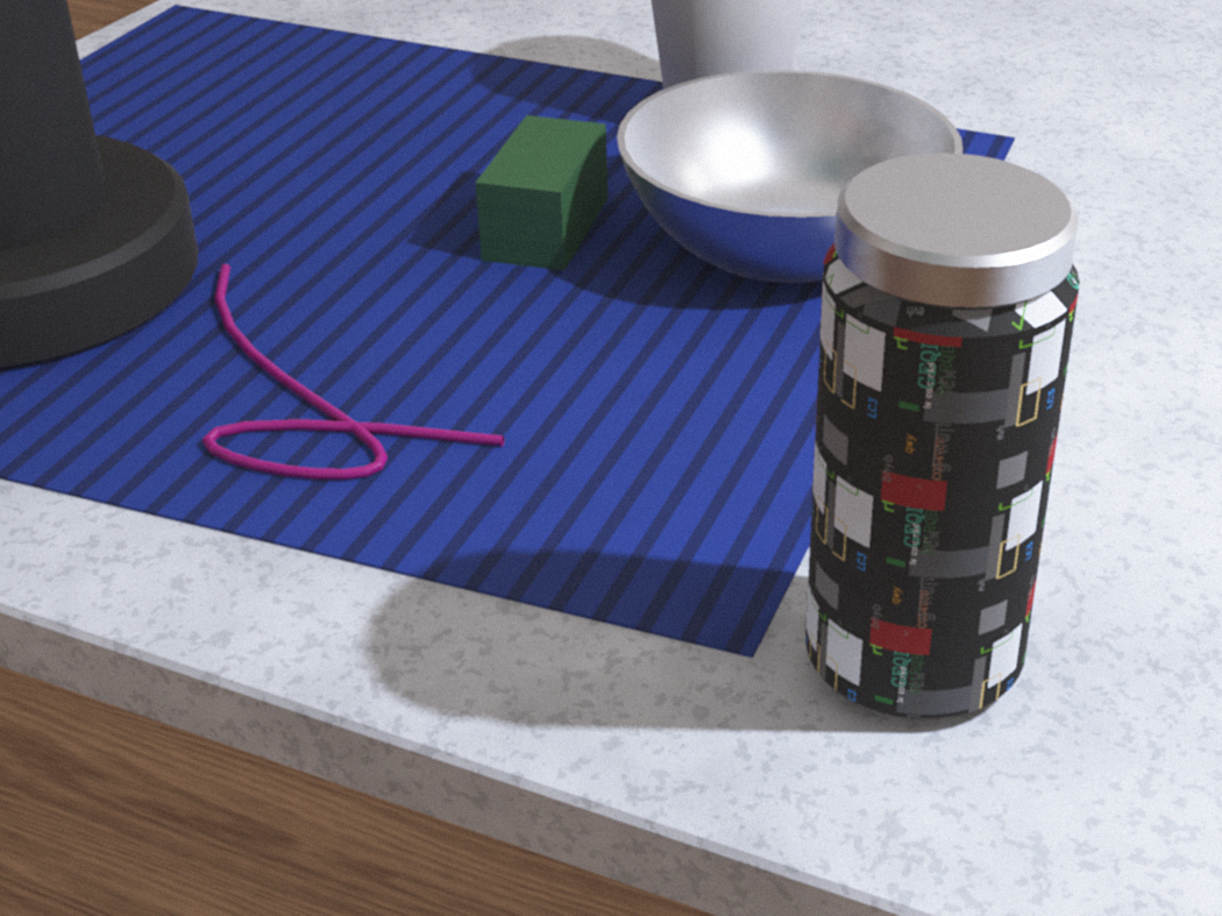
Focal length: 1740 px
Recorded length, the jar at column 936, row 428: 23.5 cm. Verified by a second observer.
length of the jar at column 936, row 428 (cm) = 23.5
